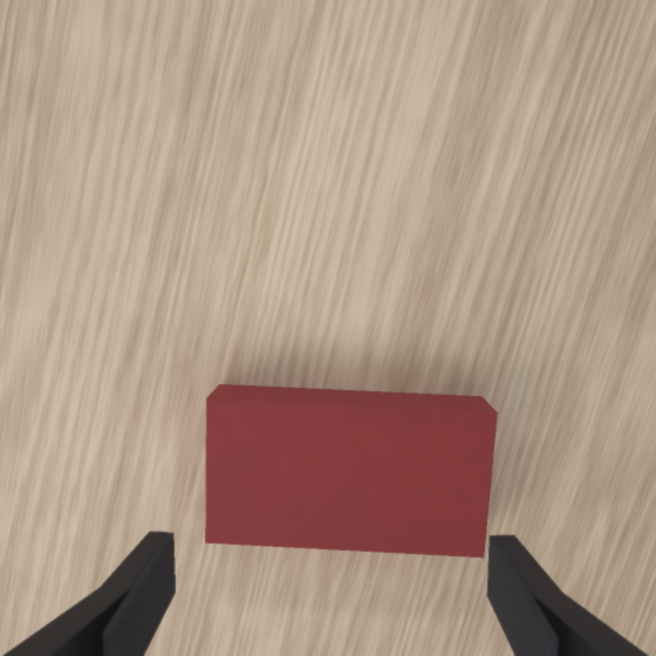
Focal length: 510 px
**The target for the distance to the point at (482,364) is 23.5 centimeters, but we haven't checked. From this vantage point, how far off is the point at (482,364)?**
around 19.6 centimeters

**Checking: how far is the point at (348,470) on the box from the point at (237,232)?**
around 9.6 centimeters

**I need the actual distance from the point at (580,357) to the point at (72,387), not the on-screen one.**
around 19.9 centimeters

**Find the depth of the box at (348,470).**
around 18 centimeters

